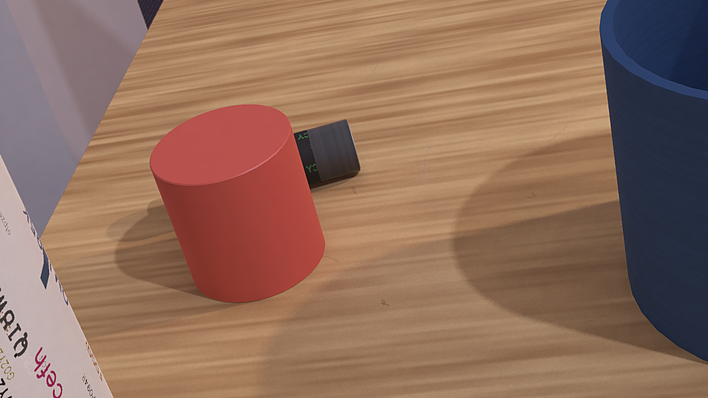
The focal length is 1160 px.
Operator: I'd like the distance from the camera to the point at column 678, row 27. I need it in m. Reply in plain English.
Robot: Approximately 0.312 meters.
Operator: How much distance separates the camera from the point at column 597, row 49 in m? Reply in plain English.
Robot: The camera is 0.428 meters from the point at column 597, row 49.
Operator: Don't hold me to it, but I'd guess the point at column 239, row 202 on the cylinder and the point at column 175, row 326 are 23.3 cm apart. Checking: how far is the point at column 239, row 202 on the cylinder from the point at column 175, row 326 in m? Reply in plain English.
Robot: The distance is about 0.046 meters.
